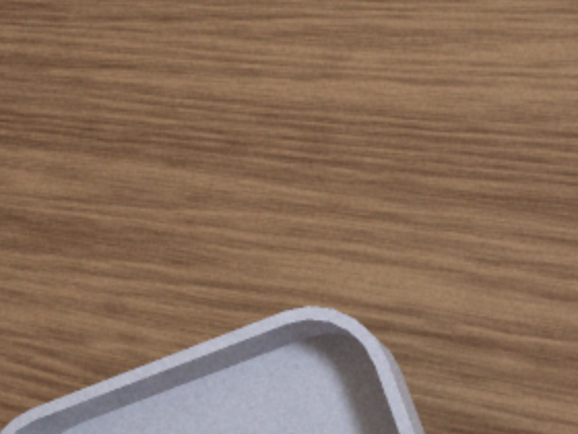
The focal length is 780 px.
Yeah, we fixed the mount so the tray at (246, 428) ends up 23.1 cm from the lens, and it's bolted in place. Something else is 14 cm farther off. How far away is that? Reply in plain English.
That comes to 37.1 cm.
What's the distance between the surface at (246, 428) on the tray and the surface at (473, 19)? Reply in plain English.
Straight line: 14.7 cm.
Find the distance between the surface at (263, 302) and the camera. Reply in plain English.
The depth is 24.4 cm.
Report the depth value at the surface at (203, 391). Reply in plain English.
The camera is 23.8 cm from the surface at (203, 391).
